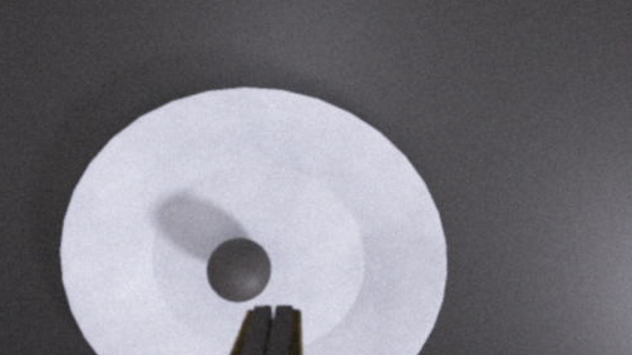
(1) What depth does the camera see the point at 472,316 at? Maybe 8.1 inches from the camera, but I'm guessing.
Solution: About 16.9 inches.
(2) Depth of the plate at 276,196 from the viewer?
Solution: It's roughly 15.5 inches from the lens.
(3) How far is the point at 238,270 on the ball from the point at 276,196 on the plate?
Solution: Around 2.1 inches, point to point.
